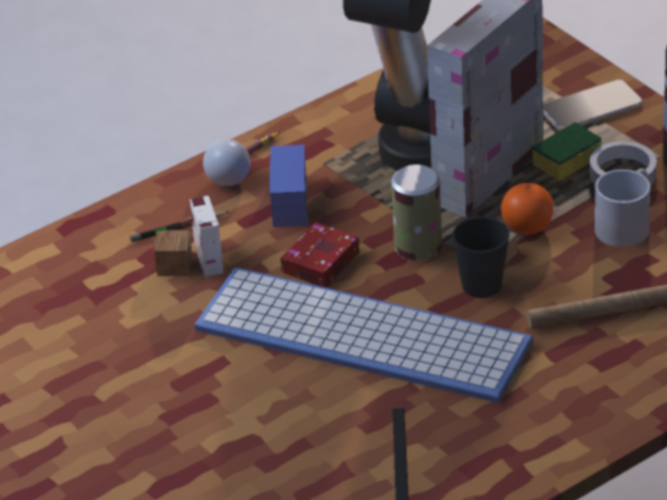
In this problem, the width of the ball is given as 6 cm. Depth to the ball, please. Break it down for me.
Actual size ~ 6.0 cm (as stated)
Edge pixels: (203, 162), (249, 162)
Size in pixels = 249 - 203 = 46 px
Focal length ~ 2830 px
Depth = focal length * actual size / size in pixels = 2830 * 6.0 / 46 = 369.1 cm
